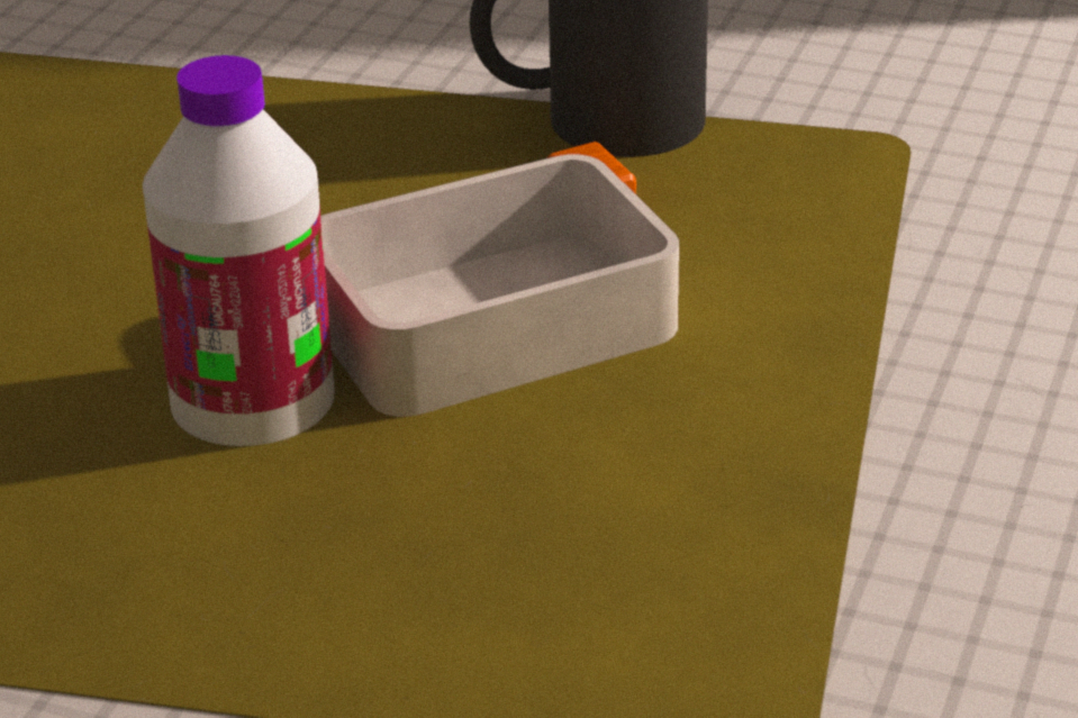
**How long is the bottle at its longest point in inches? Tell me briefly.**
The true length of the bottle, not its pixel size, is 5.9 inches.

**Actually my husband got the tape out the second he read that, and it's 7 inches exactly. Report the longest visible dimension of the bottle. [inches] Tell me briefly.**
The overall length of the bottle works out to 7 inches.

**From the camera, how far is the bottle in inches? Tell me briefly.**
The bottle is at a depth of 39.5 inches.

